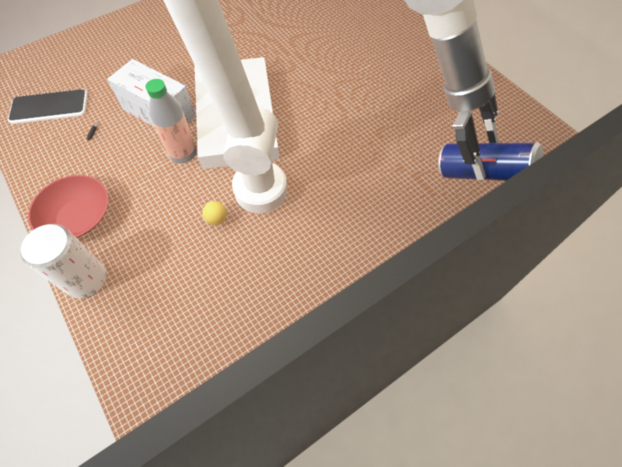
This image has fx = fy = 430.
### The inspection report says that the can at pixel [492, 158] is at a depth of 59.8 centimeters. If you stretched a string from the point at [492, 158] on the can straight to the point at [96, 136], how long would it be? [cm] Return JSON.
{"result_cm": 70.6}

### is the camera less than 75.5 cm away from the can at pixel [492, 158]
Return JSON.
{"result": true}

